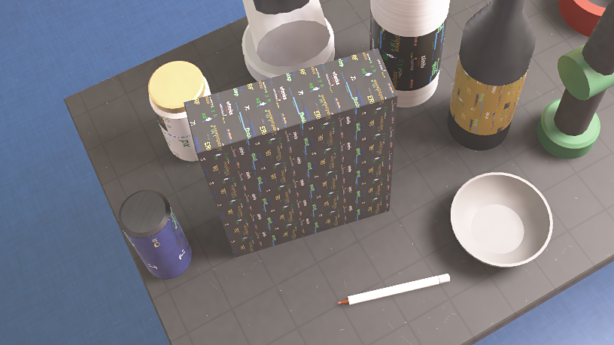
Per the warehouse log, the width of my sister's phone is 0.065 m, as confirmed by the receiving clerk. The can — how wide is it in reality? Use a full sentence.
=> The width of the can is 0.05 m.
